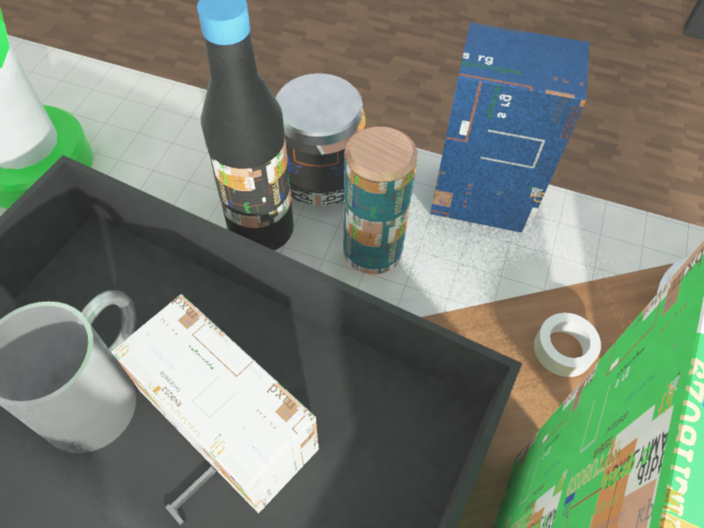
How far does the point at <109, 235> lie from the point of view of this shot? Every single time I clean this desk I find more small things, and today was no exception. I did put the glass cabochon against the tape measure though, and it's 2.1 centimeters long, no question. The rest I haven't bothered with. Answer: 56.8 centimeters
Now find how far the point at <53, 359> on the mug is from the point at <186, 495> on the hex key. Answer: 14.2 centimeters
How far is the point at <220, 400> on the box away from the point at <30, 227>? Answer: 23.6 centimeters
